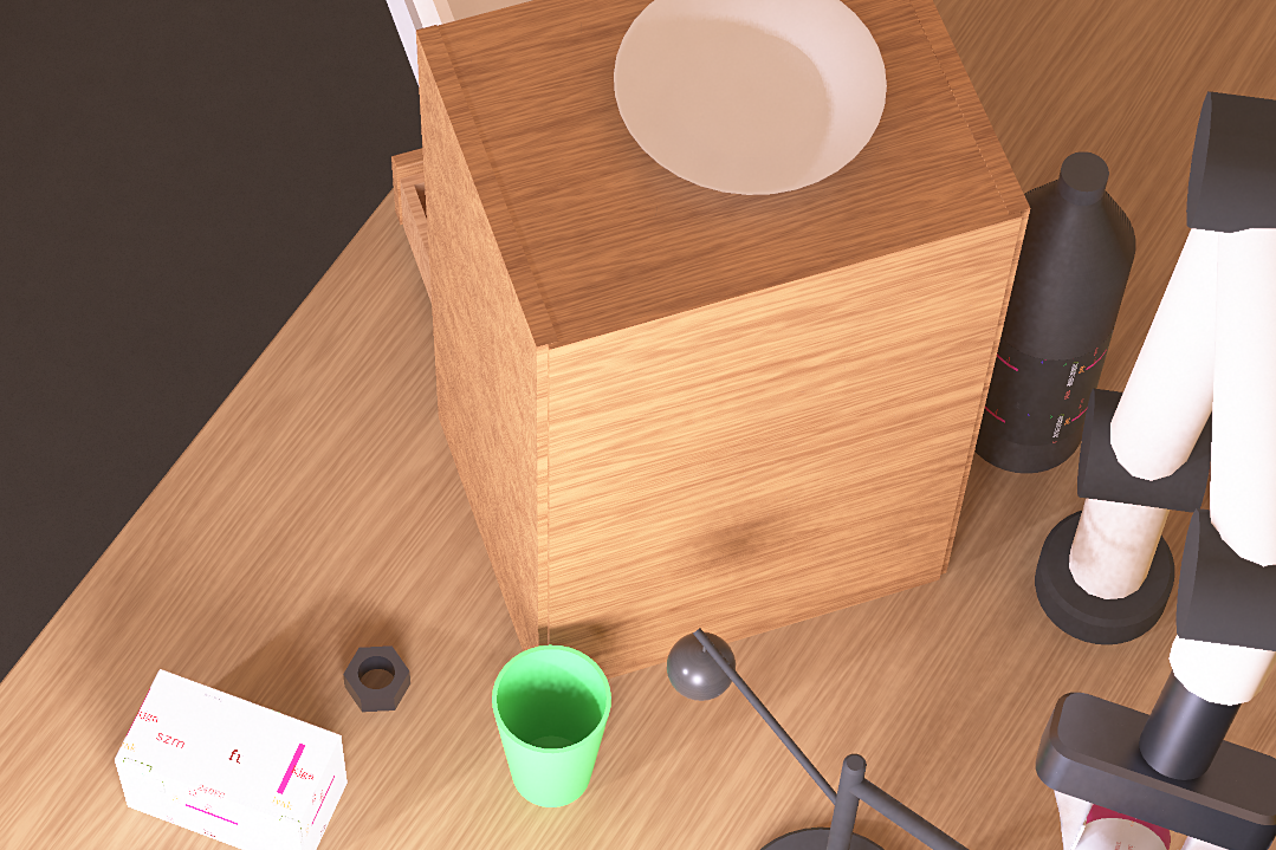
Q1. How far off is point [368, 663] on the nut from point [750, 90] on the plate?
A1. 0.53 metres

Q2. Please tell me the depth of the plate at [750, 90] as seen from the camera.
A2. 1.93 metres

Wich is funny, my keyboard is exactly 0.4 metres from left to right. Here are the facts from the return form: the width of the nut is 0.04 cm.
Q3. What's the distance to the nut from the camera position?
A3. 2.25 metres

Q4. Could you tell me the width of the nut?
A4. About 0.04 metres, going by the photo. Is 0.04 cm a typo?

